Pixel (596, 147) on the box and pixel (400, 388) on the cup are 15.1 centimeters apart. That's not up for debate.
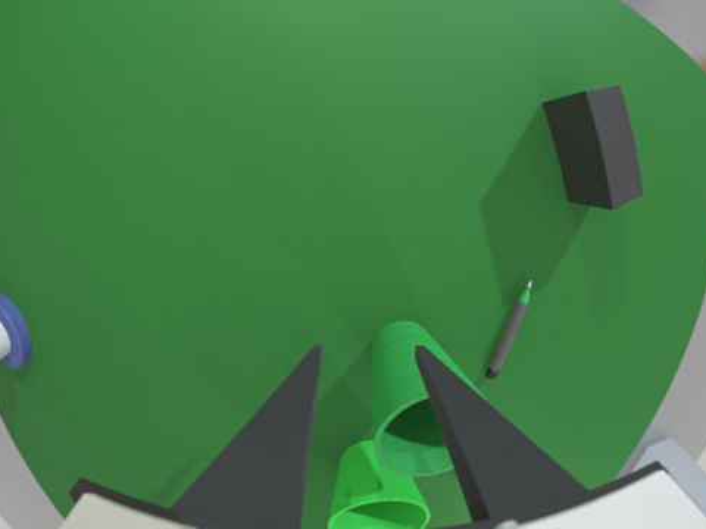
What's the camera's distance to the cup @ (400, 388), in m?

0.12

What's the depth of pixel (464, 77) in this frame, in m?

0.152

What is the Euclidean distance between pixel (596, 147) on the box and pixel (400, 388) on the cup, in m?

0.151

